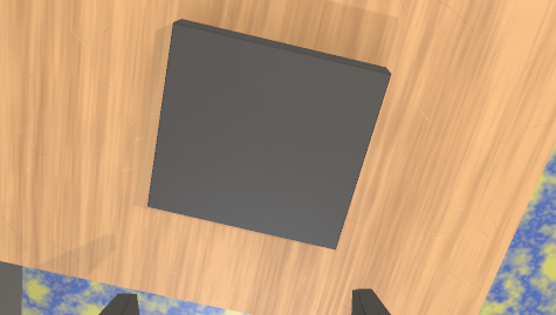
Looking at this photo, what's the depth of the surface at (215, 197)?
324 millimeters
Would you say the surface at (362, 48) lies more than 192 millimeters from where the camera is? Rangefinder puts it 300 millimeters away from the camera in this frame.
Yes
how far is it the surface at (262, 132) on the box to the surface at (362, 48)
81 millimeters
